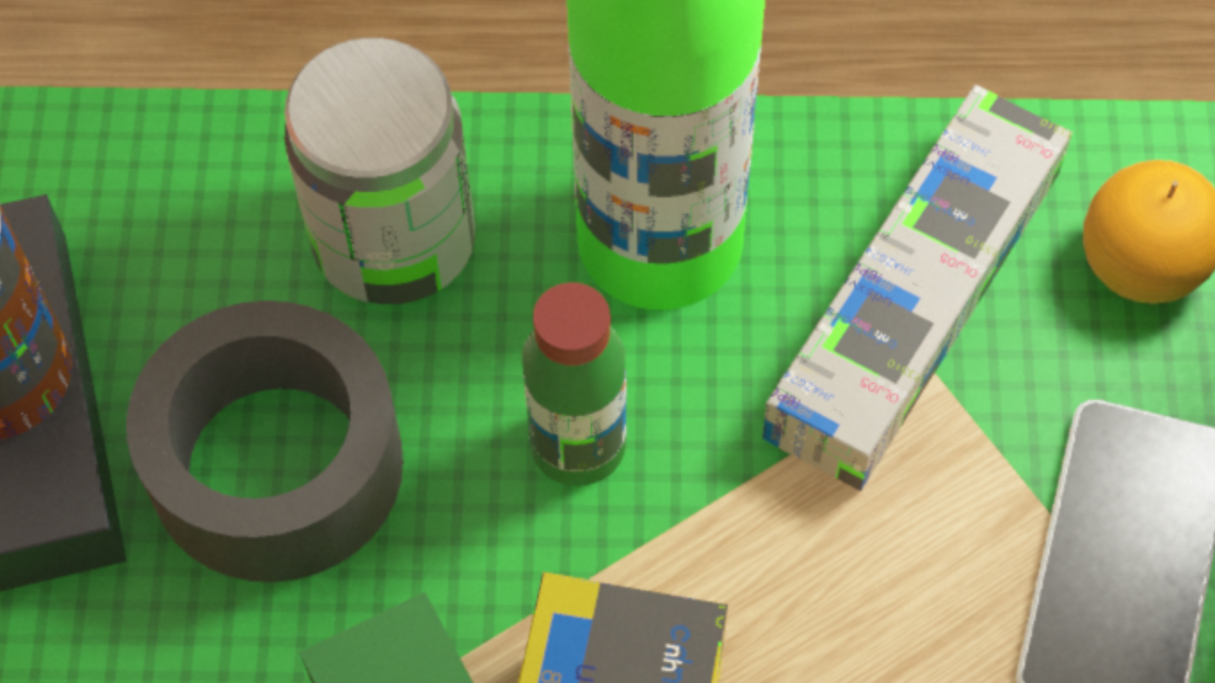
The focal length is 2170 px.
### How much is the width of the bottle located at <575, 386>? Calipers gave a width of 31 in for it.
It looks closer to 1.6 in, so I'd double-check that 31 in.

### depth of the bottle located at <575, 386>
approximately 34.2 in

